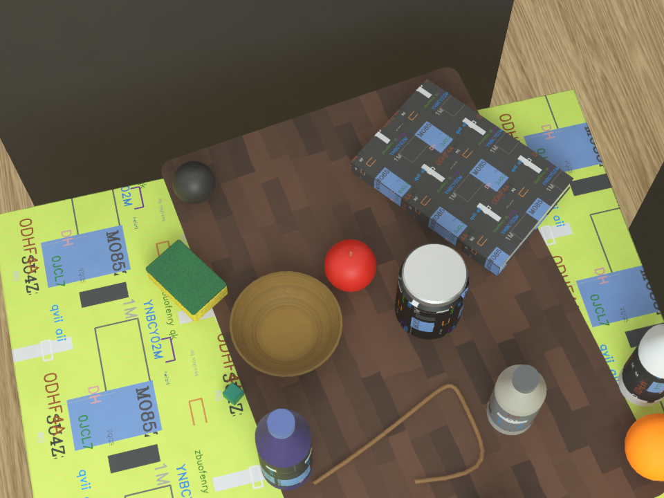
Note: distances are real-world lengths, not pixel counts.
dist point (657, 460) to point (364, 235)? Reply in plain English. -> Approximately 0.47 m.
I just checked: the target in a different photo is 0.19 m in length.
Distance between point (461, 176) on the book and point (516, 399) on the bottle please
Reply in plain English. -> I get 0.34 m.
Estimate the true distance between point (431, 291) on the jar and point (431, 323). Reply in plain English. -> I'd say 0.06 m.
